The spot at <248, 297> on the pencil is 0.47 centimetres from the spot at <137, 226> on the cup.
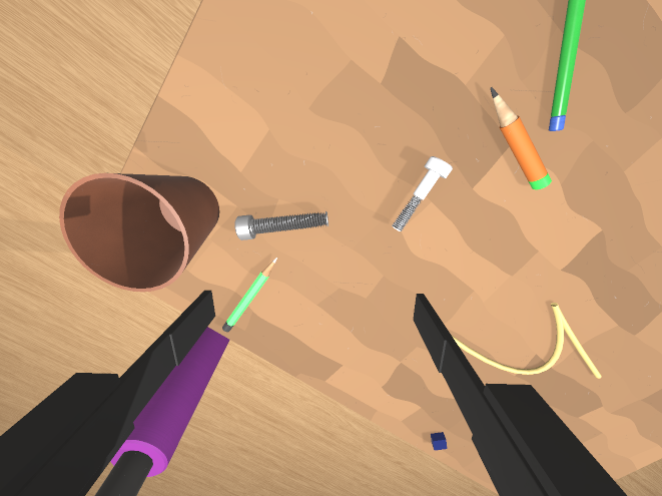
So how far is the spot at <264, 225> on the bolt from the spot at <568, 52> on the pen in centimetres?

29.2 centimetres

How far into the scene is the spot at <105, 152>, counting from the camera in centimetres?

99.9 centimetres

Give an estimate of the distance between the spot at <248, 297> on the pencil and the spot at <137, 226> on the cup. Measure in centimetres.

About 12.9 centimetres, going by the photo. Is 0.47 centimetres a typo?

